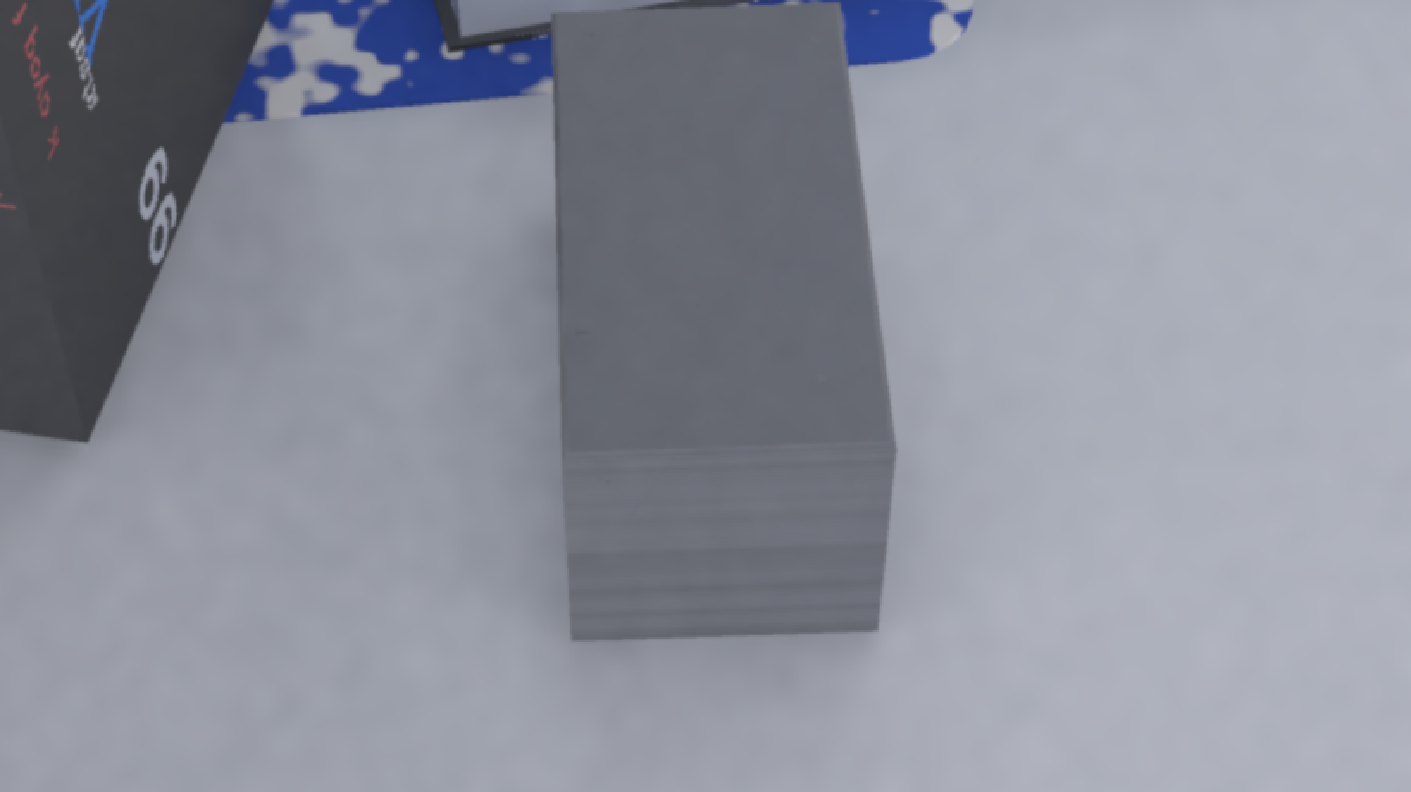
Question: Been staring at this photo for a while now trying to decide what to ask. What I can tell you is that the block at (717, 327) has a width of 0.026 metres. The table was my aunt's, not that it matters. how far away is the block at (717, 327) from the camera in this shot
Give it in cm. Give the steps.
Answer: True size = 2.6 cm (as stated)
Edges: (559, 327), (879, 316)
Apparent size = √((879 − 559)² + (327 − 316)²) = 320 px
Focal length ≈ 2670 px
Depth = focal length × true size ÷ apparent size = 2670 × 2.6 ÷ 320 = 21.7 cm
